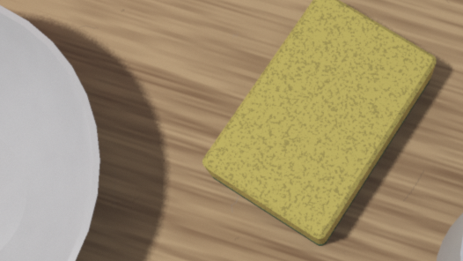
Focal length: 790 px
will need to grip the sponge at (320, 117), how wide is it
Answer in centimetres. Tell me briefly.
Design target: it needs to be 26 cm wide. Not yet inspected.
Approximately 7 cm.
